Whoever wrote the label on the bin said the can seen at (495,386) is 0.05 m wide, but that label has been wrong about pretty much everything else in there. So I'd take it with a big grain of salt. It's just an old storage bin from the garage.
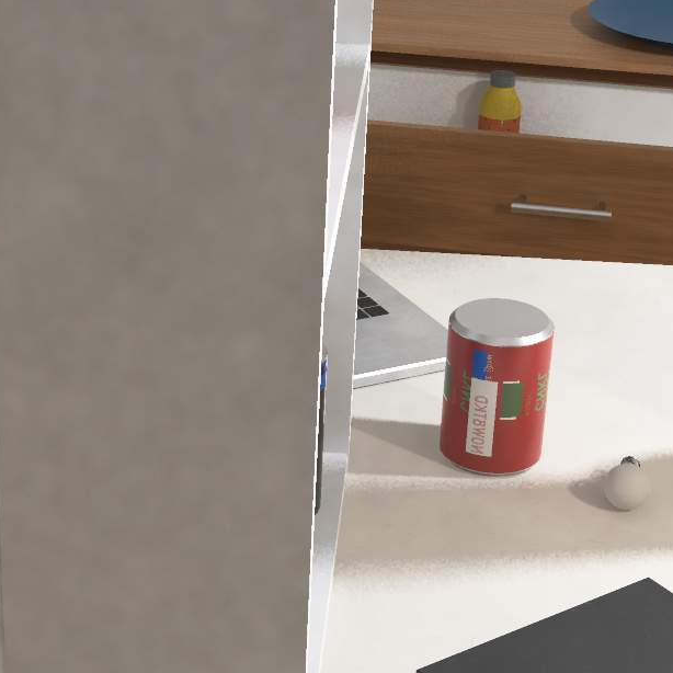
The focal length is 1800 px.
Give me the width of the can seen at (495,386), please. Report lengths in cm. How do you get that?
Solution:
Depth ≈ 127.2 cm
Opposite edges: (444, 382), (547, 392)
Apparent size = √((547 − 444)² + (392 − 382)²) = 103 px
Real size = depth × apparent size / focal length = 127.2 × 103 / 1800 = 7.3 cm
